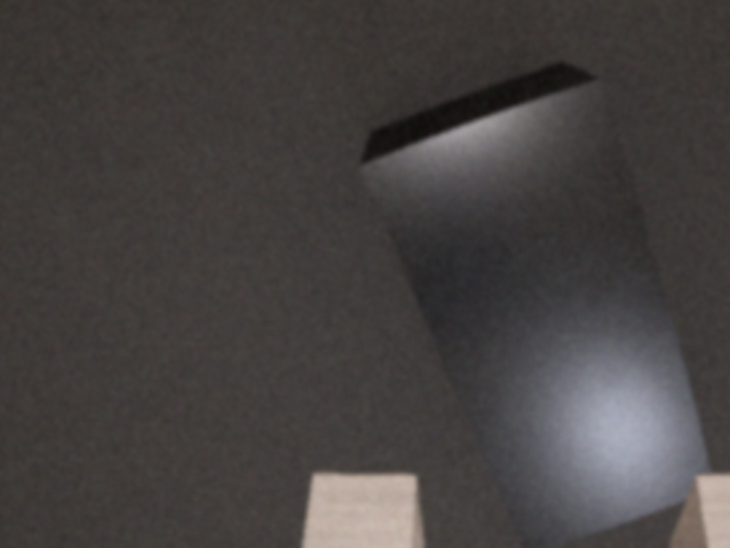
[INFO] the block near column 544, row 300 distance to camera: 6.8 inches.
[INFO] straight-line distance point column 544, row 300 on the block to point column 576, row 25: 3 inches.
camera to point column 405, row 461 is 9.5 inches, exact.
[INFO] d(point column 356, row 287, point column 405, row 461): 2.3 inches.
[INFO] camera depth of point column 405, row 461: 9.5 inches.
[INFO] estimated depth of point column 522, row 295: 6.8 inches.
